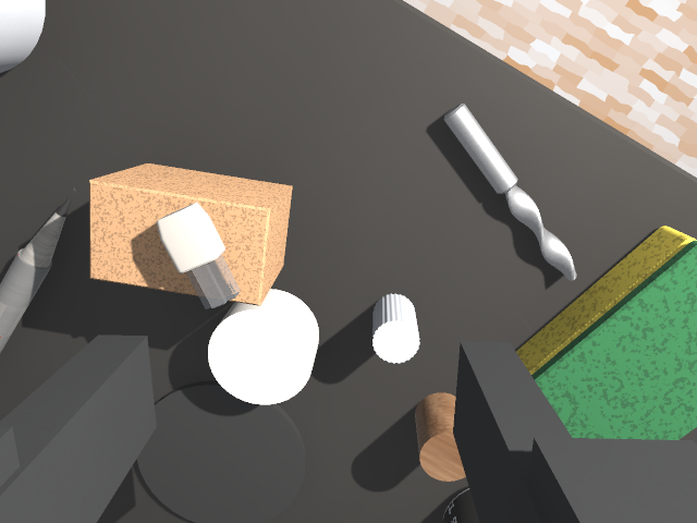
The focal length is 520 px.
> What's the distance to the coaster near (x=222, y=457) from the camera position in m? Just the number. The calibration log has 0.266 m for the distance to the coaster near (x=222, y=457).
0.266
